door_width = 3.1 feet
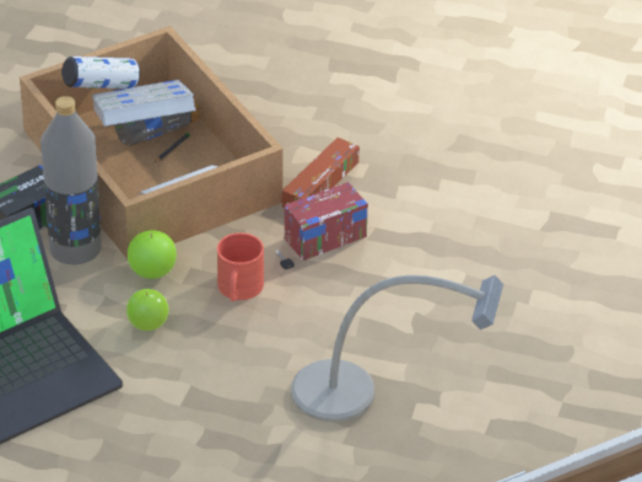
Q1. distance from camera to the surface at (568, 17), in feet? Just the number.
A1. 15

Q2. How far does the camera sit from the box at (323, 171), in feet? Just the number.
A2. 13.7

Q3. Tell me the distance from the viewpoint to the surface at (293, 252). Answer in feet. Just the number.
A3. 13.3

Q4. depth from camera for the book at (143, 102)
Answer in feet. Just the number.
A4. 13.3

